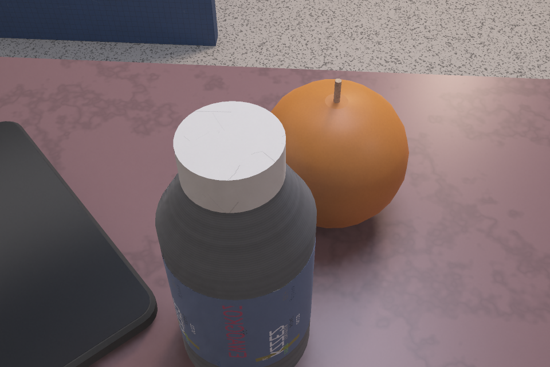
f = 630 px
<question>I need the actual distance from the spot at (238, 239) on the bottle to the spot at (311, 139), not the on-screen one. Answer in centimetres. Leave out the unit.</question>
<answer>7.7</answer>
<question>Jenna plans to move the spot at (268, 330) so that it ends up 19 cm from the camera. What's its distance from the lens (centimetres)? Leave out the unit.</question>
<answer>20.1</answer>
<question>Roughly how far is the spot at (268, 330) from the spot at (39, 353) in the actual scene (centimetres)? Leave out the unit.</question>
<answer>9</answer>
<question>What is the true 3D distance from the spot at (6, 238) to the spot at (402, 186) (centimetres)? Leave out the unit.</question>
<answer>17.5</answer>
